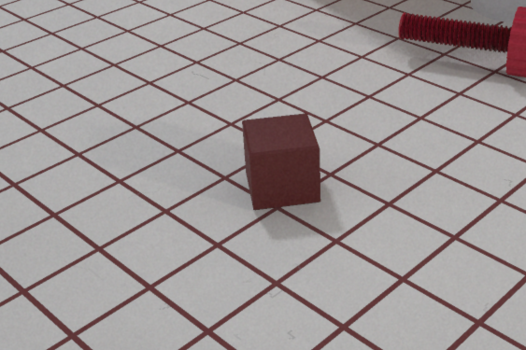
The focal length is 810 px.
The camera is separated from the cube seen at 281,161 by 34.5 cm.
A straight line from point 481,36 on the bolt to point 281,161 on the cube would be 16.8 cm long.
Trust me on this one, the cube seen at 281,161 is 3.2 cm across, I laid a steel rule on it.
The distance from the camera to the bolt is 46.6 cm.
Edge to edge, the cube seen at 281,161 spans 3.2 cm.
